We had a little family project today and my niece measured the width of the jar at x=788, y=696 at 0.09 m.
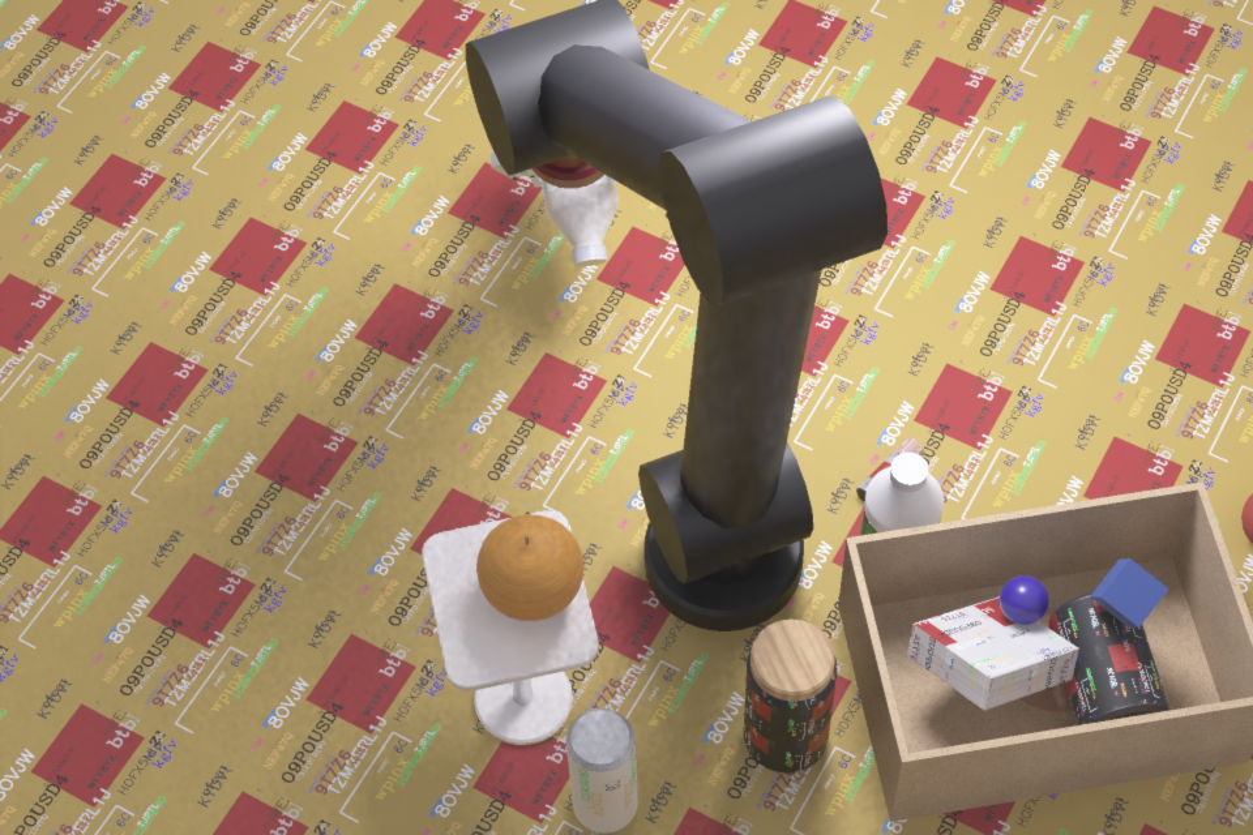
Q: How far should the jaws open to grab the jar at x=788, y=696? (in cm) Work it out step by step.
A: Physical size ≈ 9.0 cm (your figure)
There's nothing to calculate: the width is 9.0 cm.
